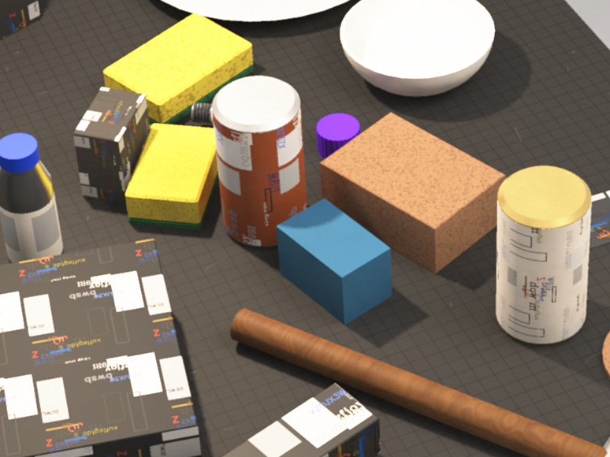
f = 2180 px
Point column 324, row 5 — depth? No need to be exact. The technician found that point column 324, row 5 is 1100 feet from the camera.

It looks closer to 6 feet, so I'd double-check that 1100 feet.

